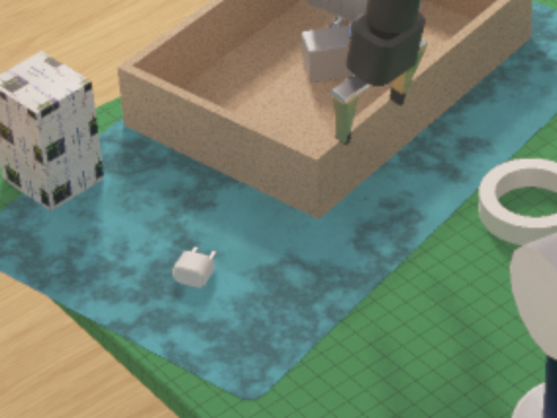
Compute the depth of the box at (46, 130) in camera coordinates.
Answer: 189 centimetres
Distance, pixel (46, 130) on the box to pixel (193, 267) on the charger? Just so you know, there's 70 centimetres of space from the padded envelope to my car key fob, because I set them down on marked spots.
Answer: 20 centimetres
